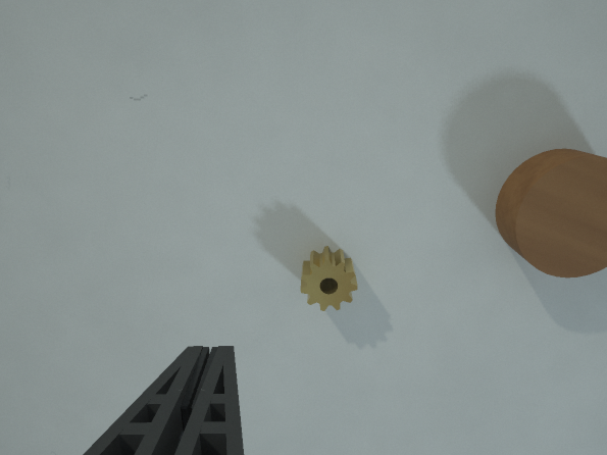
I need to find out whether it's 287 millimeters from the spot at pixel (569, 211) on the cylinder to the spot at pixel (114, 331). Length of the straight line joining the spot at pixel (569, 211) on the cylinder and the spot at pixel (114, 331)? 218 millimeters
